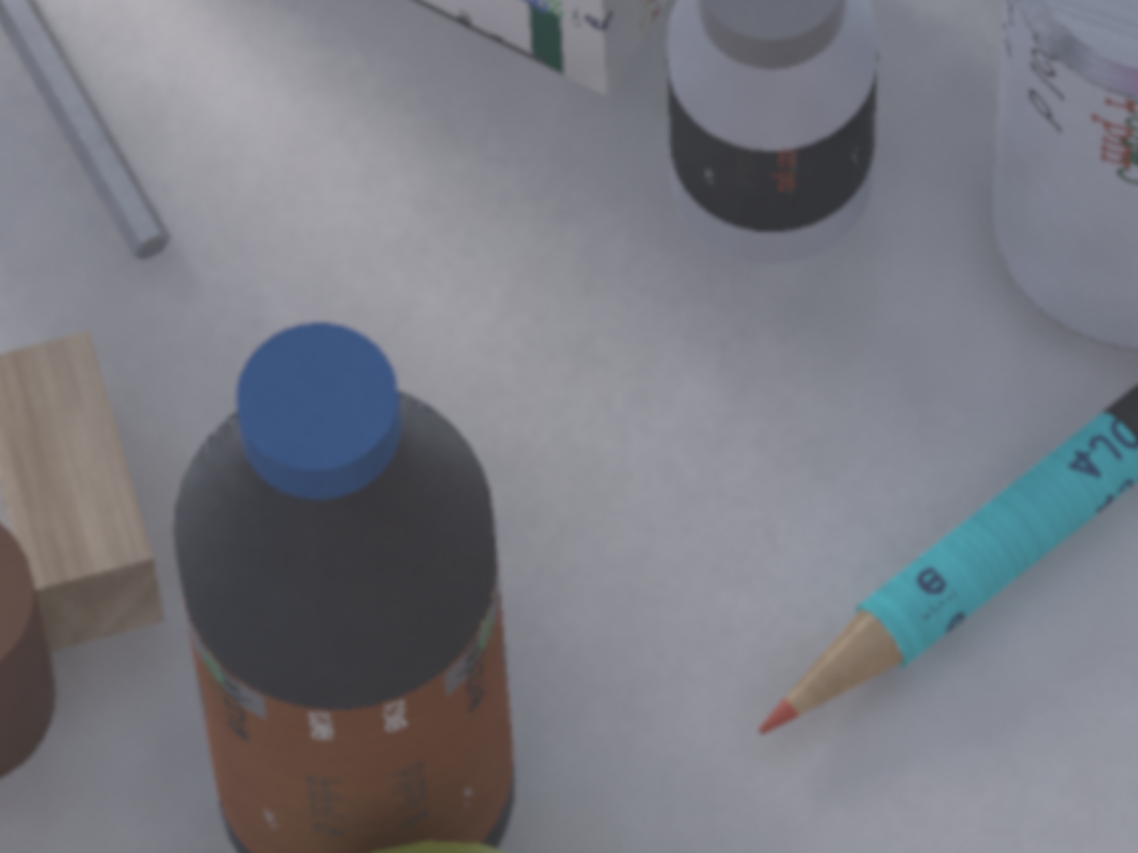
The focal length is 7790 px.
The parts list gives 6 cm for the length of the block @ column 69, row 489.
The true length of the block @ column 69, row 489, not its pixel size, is 6 cm.
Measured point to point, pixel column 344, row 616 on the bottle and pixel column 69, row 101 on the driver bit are 23 cm apart.
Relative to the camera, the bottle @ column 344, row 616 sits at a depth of 142 cm.
